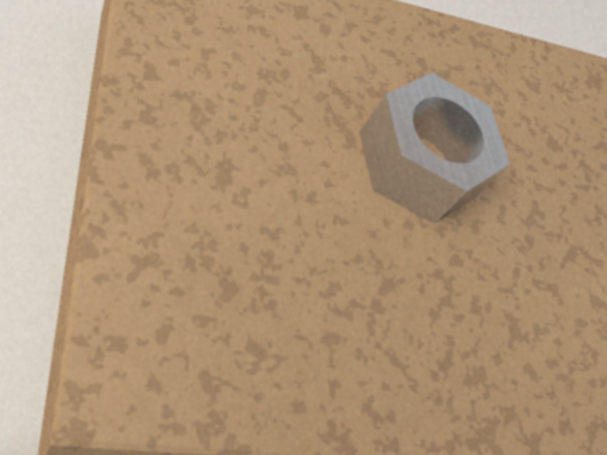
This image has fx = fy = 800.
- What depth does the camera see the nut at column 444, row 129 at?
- 17.3 cm.
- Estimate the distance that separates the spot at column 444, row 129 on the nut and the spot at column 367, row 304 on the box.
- 4.6 cm.
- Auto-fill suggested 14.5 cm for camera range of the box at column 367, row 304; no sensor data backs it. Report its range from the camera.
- 15.1 cm.
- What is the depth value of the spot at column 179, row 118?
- 15.6 cm.
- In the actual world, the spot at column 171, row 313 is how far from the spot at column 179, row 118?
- 4.1 cm.
